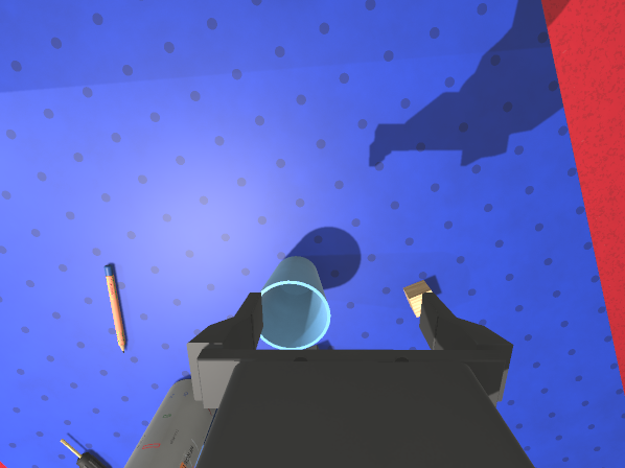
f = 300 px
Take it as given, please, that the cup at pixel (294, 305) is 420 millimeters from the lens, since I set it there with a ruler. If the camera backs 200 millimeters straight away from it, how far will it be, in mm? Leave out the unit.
620
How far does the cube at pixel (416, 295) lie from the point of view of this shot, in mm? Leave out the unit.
413
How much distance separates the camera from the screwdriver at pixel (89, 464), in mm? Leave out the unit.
529
